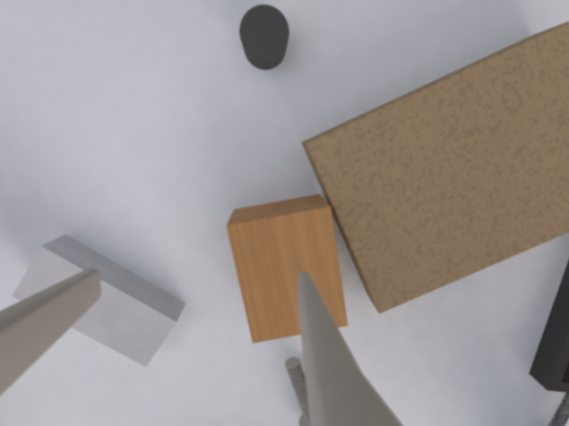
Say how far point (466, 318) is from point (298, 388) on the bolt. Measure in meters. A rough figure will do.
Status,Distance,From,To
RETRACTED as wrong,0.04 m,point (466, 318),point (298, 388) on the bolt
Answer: 0.12 m.
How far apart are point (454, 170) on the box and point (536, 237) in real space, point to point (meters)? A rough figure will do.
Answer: 0.06 m.
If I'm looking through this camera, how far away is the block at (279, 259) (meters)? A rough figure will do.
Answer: 0.17 m.
